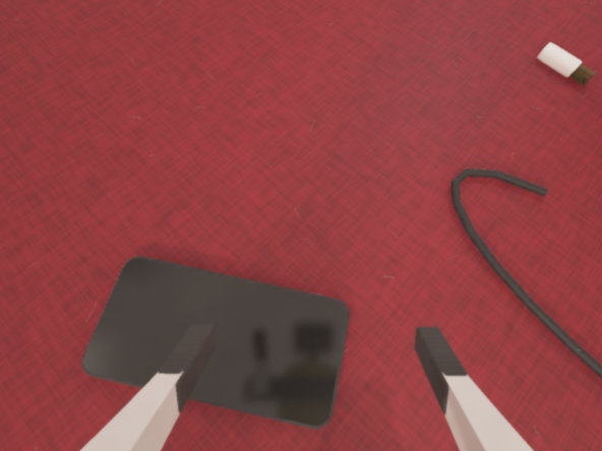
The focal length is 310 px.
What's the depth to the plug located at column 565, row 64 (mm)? Close to 258 millimeters.
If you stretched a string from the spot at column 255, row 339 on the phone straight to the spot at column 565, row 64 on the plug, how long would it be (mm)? Somewhere around 346 millimeters.
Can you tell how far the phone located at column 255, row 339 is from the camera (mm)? It's 199 millimeters away.
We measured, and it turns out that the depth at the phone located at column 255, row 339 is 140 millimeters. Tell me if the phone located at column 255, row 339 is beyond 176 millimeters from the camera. no
